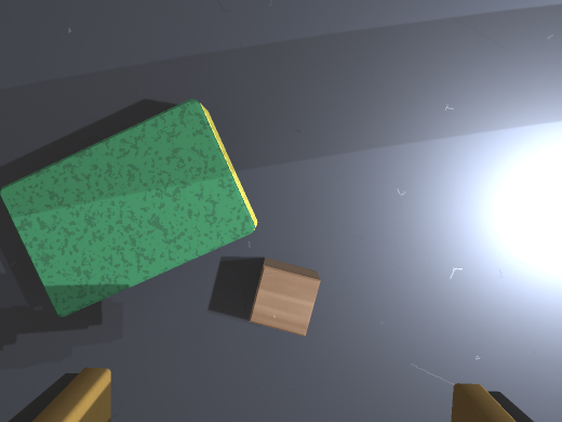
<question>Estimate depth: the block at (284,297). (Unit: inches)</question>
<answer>8.2 inches.</answer>
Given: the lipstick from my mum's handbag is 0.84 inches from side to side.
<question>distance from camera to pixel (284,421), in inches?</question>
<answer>9.3 inches.</answer>
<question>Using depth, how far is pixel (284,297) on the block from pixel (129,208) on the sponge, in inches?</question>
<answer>2.8 inches.</answer>
